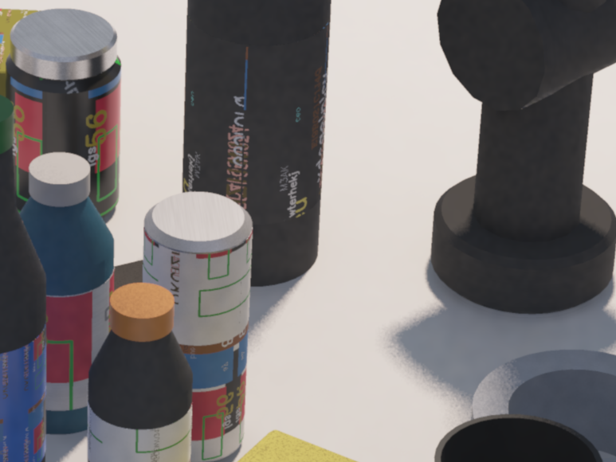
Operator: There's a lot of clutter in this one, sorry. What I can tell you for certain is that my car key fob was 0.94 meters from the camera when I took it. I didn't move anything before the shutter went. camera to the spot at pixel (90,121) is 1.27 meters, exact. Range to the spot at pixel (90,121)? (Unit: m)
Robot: 1.27 meters, as you mentioned.
